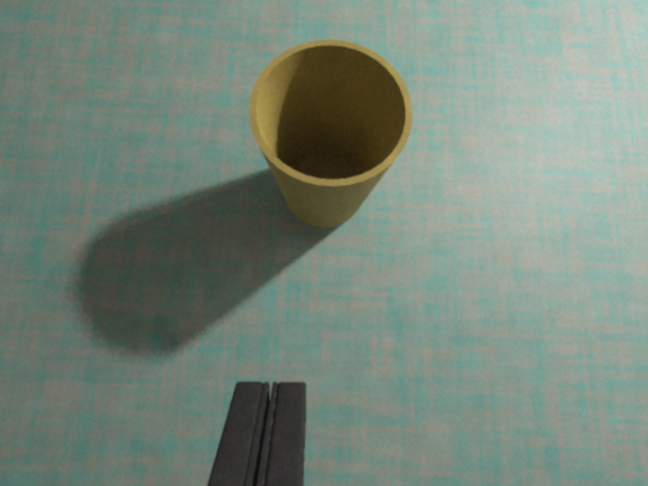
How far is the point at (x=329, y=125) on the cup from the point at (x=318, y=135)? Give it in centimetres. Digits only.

1.1

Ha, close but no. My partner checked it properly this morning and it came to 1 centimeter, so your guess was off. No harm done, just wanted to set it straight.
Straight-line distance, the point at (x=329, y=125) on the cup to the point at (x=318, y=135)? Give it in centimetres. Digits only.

1

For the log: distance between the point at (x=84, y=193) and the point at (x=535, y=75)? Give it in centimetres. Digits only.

27.6

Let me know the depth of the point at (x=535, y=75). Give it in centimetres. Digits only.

28.8

